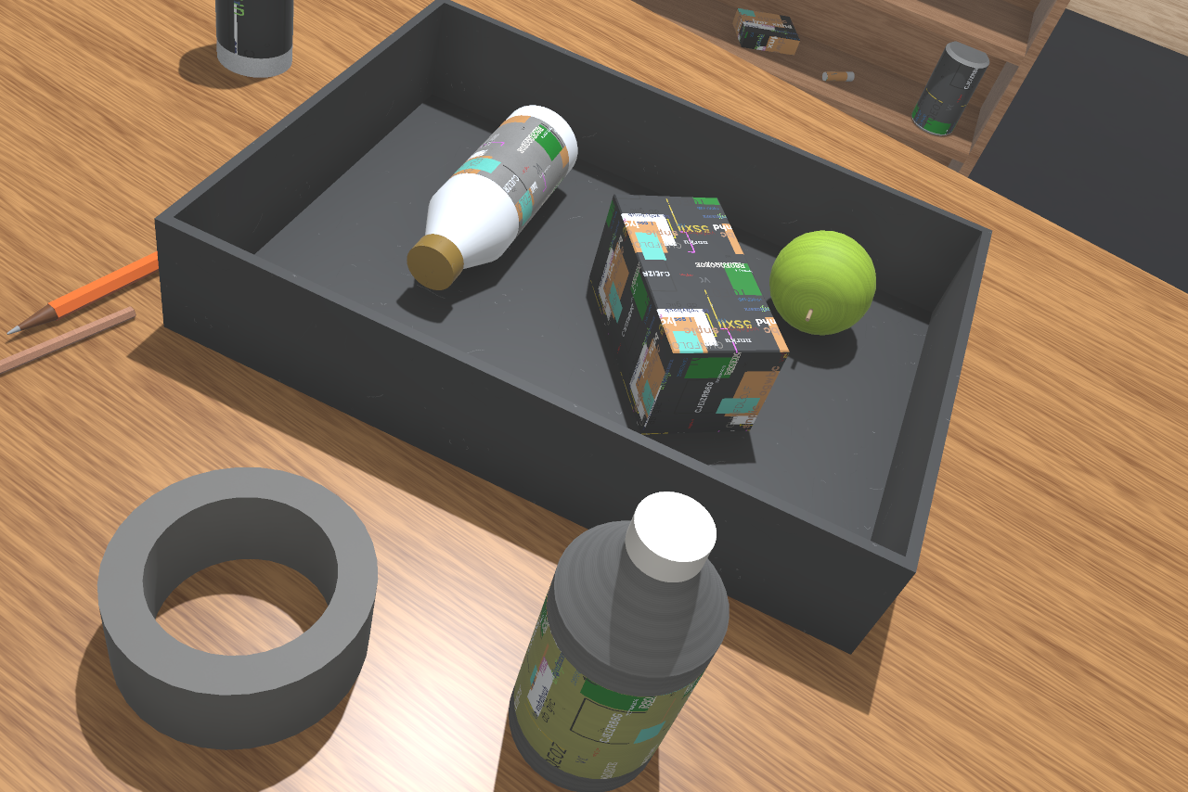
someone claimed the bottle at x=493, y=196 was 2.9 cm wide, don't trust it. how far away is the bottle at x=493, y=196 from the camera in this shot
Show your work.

True span ≈ 5.1 cm
Edge pixels: (458, 170), (522, 229)
Span in pixels = √((522 − 458)² + (229 − 170)²) = 87 px
Focal length ≈ 1080 px
Depth = focal length × true span ÷ span in pixels = 1080 × 5.1 ÷ 87 = 63.3 cm
